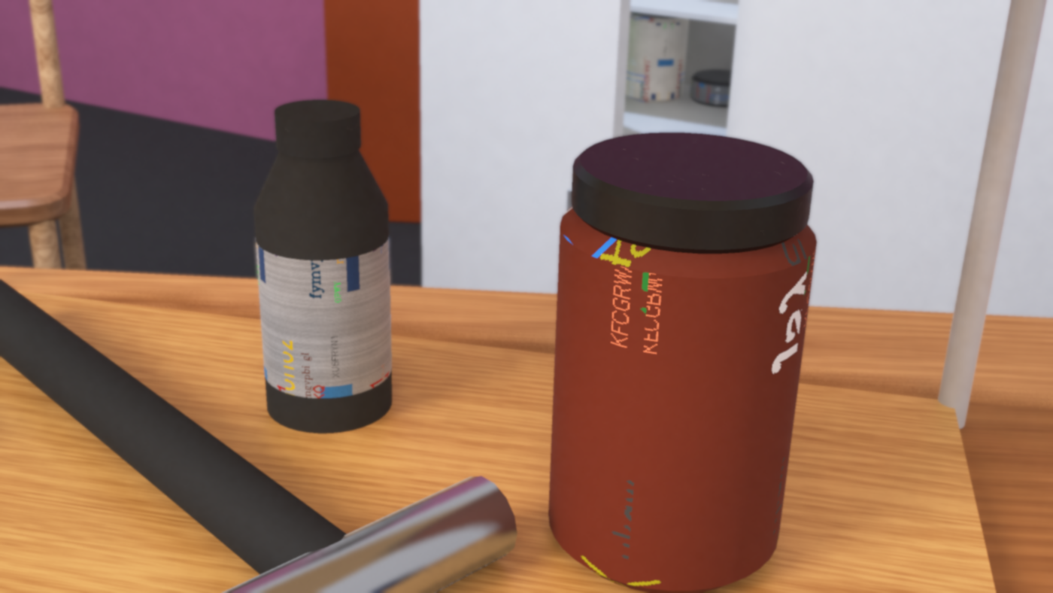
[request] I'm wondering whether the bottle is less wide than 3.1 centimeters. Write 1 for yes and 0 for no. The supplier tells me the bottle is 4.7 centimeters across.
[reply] 0
